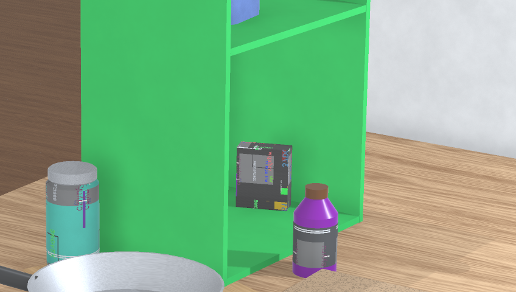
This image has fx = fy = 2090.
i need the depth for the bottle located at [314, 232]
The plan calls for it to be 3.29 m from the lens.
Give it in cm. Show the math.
Actual span ≈ 11.7 cm
Edge pixels: (314, 273), (316, 183)
Span in pixels = √((316 - 314)² + (273 - 183)²) = 90 px
Distance = focal length · actual span / span in pixels = 2090 · 11.7 / 90 = 271.7 cm
